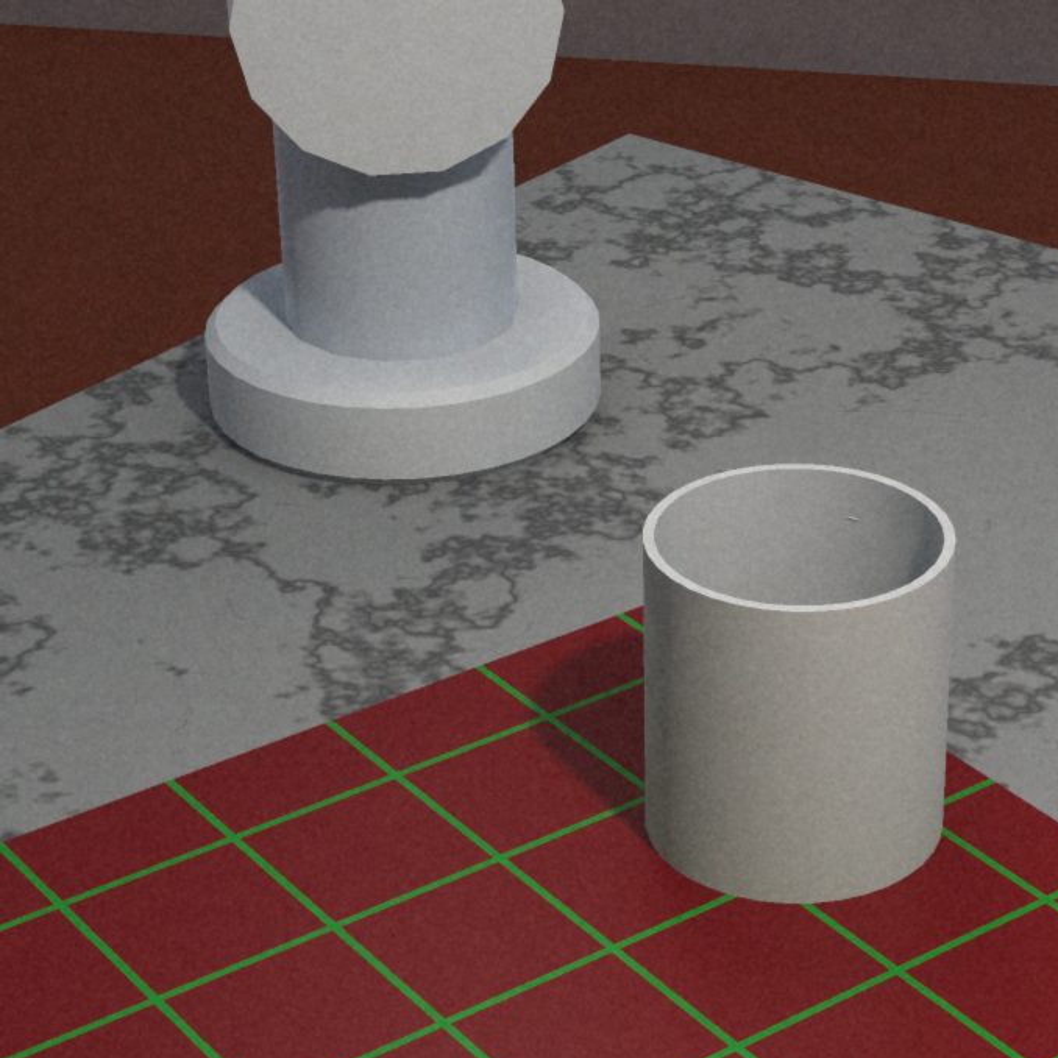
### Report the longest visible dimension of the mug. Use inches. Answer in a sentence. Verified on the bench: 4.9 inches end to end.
It's 4.9 inches.

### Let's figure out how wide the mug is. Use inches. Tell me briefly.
3.2 inches wide.

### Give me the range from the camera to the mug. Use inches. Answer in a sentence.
The depth is 32 inches.

